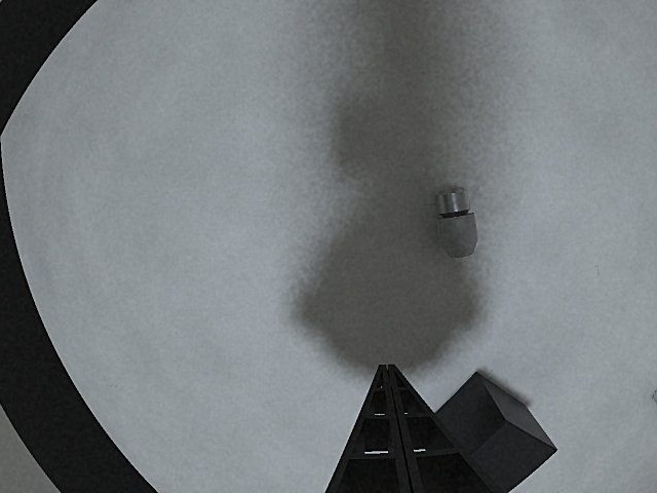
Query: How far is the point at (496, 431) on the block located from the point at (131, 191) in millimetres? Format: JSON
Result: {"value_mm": 258}
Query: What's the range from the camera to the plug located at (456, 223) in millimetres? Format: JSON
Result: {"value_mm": 135}
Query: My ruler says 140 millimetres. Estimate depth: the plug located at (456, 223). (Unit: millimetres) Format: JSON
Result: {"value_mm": 140}
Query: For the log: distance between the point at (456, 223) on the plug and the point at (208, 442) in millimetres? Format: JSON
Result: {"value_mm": 245}
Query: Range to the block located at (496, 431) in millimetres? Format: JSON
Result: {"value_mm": 115}
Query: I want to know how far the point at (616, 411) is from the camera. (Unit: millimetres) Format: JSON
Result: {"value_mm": 152}
